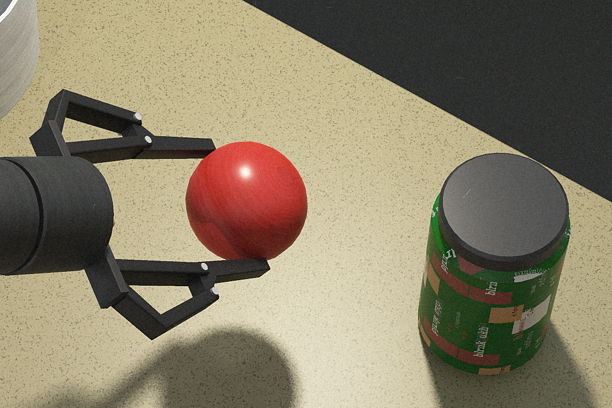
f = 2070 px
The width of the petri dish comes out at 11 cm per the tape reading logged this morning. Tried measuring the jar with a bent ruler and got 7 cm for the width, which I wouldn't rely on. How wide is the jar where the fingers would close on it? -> 7.8 cm
